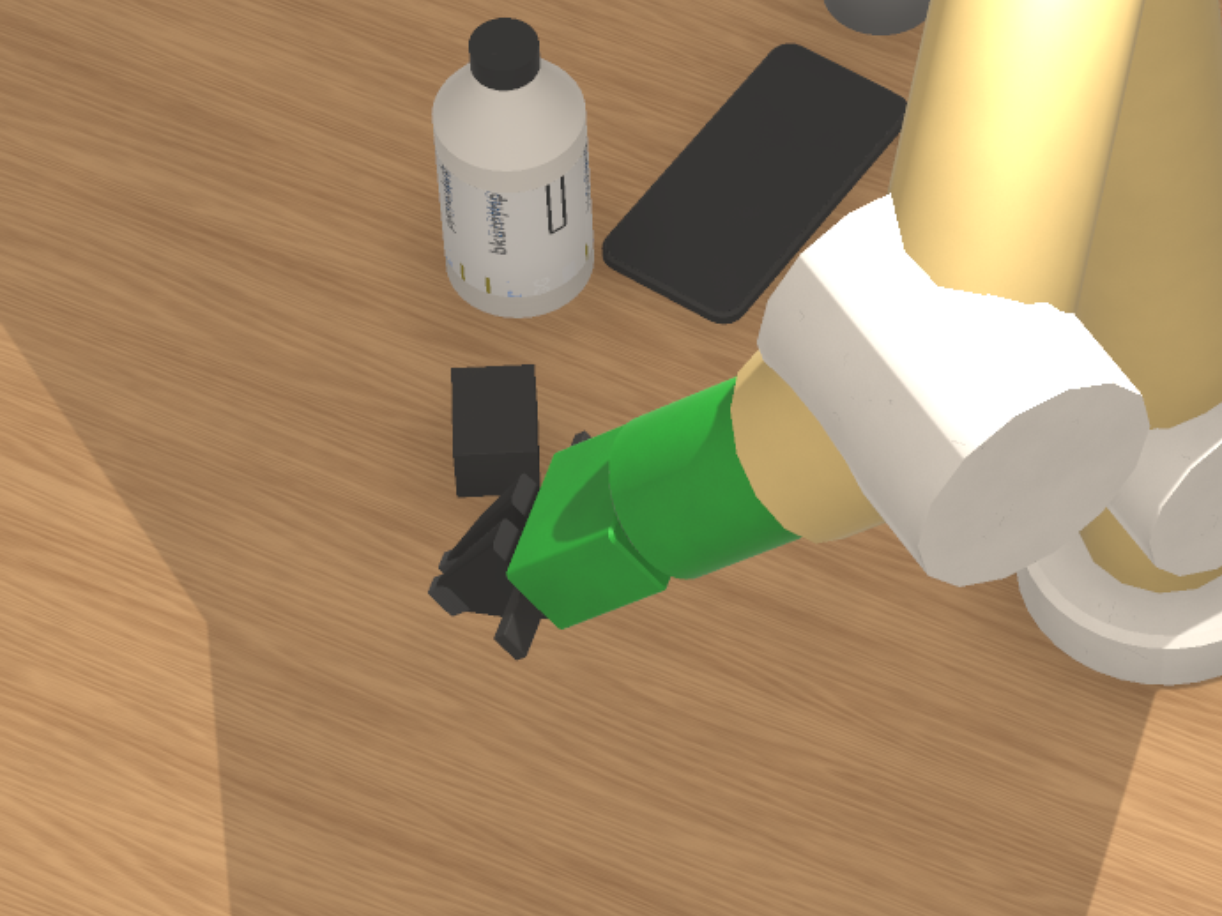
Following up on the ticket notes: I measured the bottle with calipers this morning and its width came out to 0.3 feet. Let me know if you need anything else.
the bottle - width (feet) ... 0.3
